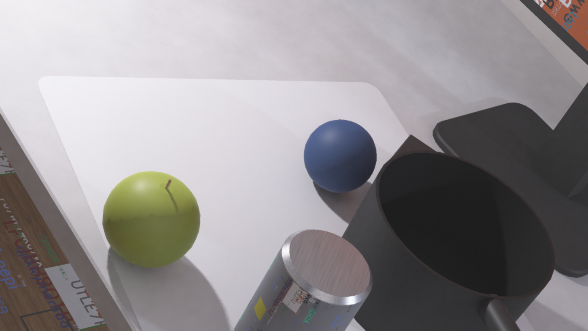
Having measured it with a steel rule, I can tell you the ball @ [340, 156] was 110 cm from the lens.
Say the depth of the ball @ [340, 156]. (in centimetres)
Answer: 110
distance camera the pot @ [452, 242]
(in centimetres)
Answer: 114.5
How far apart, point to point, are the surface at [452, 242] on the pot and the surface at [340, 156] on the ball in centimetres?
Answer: 13.6
